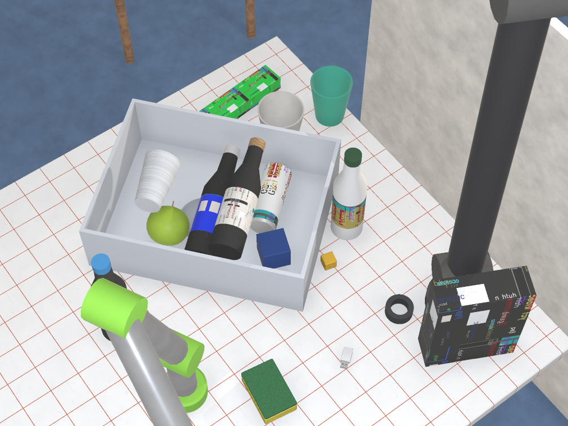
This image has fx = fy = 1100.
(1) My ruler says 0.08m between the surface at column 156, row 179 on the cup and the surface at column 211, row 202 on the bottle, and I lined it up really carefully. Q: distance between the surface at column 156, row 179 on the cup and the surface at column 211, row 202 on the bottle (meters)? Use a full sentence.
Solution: The distance from the surface at column 156, row 179 on the cup to the surface at column 211, row 202 on the bottle is 0.08m.
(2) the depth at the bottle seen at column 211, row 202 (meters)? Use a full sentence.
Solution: Measured from the camera, the bottle seen at column 211, row 202 is 1.47m away.
